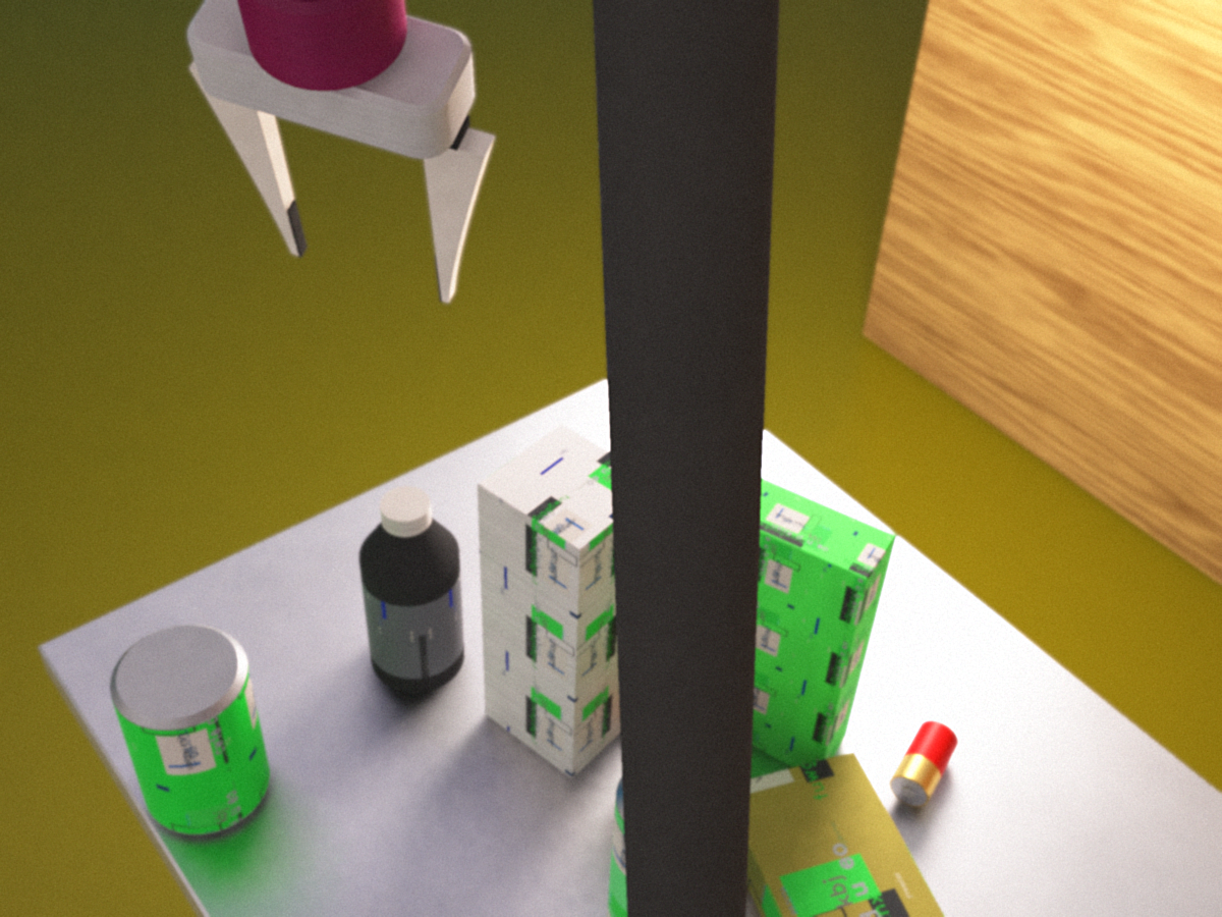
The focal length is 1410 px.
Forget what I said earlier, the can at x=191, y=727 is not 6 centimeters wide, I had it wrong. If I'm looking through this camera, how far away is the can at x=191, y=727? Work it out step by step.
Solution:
Actual size ≈ 7.1 cm
Edges: (127, 745), (256, 713)
Size in pixels = √((256 - 127)² + (745 - 713)²) = 133 px
Distance = focal length · actual size / size in pixels = 1410 · 7.1 / 133 = 75.3 cm
